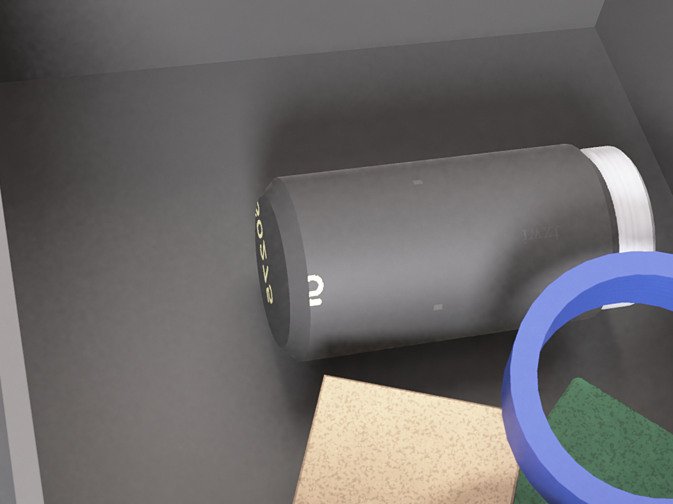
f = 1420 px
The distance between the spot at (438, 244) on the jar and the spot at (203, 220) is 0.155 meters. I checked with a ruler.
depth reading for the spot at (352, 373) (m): 0.726
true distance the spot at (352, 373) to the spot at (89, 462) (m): 0.139
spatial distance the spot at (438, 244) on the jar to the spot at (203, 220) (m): 0.155
